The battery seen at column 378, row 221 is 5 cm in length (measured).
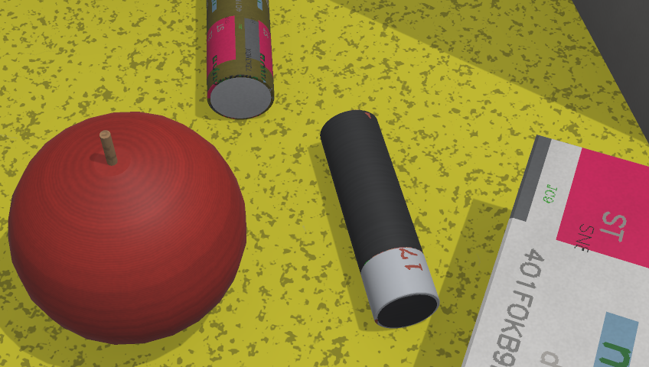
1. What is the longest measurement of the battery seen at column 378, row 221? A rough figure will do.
5 cm
